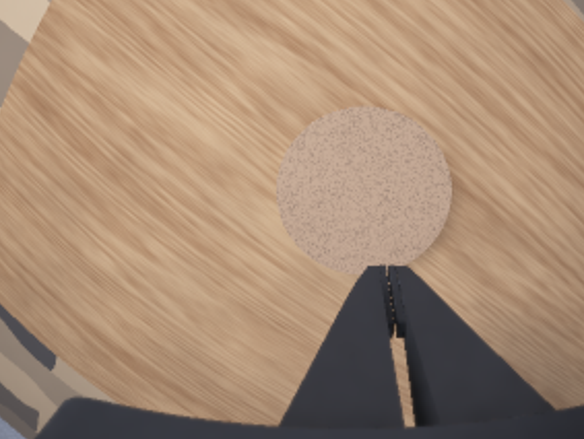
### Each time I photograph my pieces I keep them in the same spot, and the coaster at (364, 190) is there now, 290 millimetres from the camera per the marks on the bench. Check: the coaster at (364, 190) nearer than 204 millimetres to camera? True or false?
False.

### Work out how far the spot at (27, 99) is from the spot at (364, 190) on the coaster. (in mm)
Straight line: 289 millimetres.

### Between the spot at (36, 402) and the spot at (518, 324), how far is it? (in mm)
It comes to 550 millimetres.

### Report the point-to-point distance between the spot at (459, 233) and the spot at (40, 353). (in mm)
It comes to 445 millimetres.

